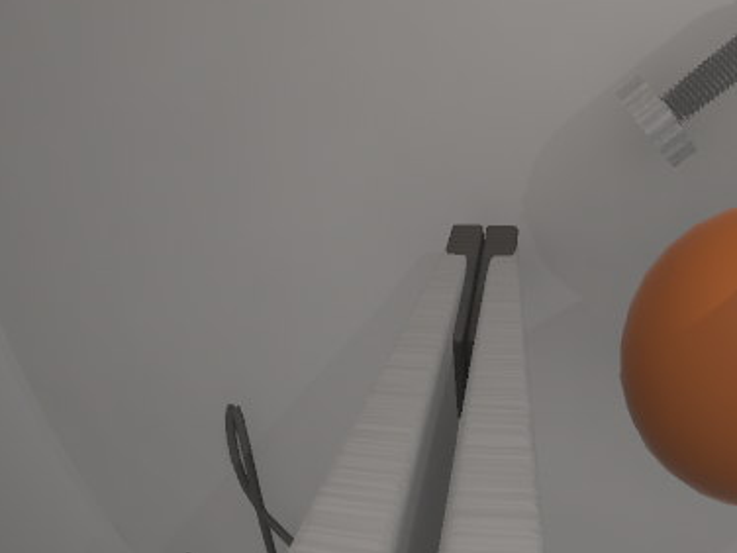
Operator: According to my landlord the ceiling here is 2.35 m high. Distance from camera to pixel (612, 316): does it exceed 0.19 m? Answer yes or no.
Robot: No.
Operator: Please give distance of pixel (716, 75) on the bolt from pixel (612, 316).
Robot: Approximately 0.06 m.
